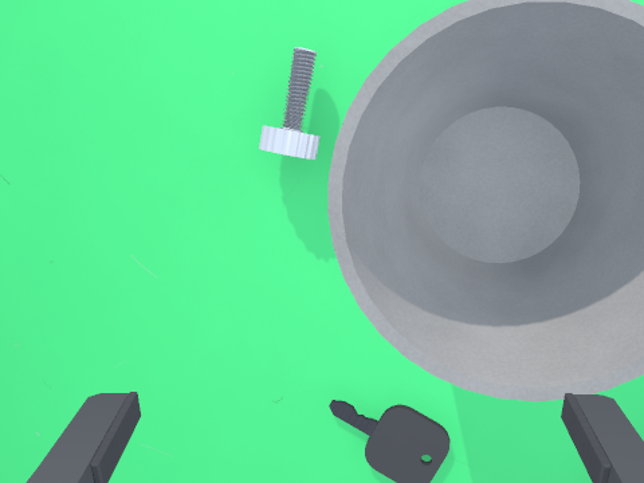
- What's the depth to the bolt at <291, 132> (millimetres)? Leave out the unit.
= 193
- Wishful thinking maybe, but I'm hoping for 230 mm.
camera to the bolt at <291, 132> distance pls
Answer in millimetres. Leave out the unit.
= 193
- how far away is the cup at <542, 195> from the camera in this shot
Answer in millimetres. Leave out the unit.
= 193
